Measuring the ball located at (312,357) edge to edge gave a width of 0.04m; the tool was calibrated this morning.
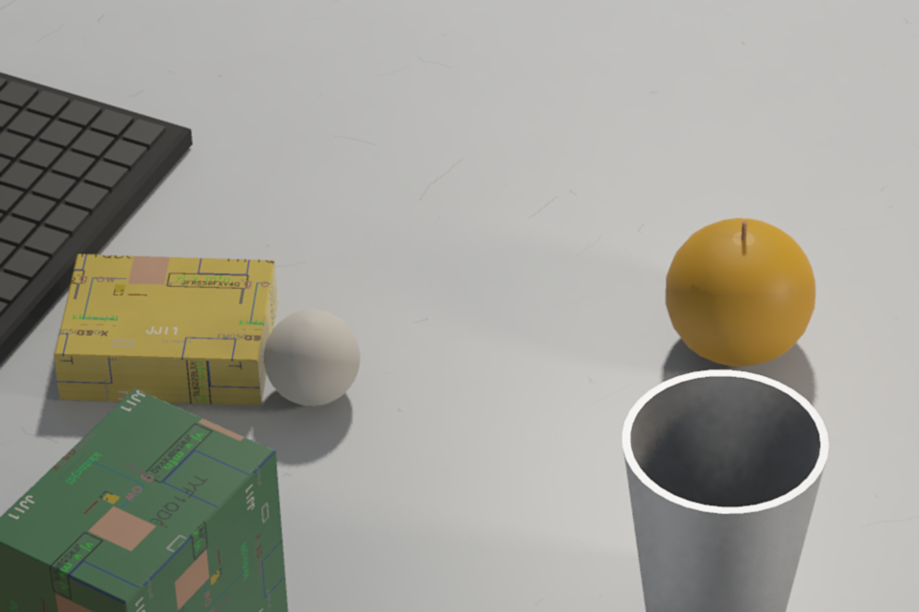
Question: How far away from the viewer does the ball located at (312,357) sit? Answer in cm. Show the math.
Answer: Physical span = 4.0 cm (as stated)
Edges: (264, 357), (360, 357)
Apparent span = 360 - 264 = 96 px
Focal length ~ 3070 px
Depth = focal length * physical span / apparent span = 3070 * 4.0 / 96 = 127.9 cm
